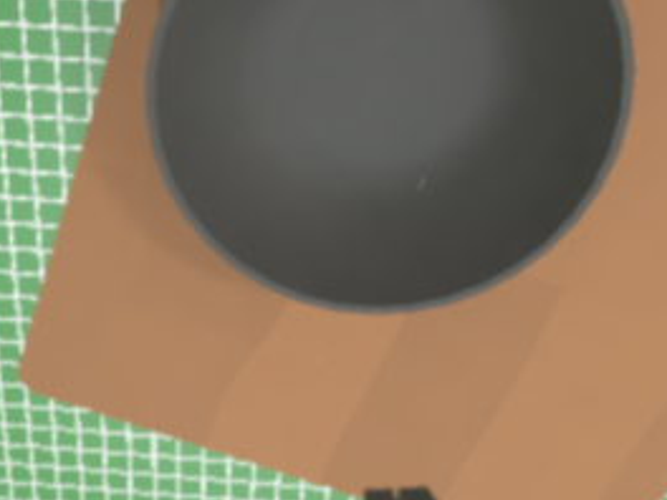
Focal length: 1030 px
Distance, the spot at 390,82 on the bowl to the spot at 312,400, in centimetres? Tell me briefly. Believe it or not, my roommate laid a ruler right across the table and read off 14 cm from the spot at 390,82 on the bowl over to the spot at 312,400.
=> I get 14 centimeters.
